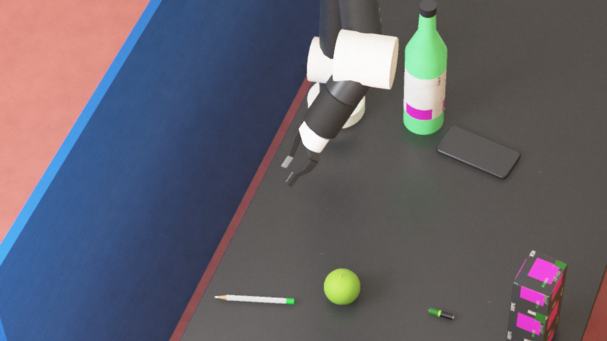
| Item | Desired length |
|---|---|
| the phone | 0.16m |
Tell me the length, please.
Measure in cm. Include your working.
Distance ≈ 316.4 cm
Opposite edges: (442, 137), (513, 167)
Size in the image = √((513 - 442)² + (167 - 137)²) = 77 px
Focal length ≈ 1700 px
Actual size = distance × size in the image / focal length = 316.4 × 77 / 1700 = 14.3 cm
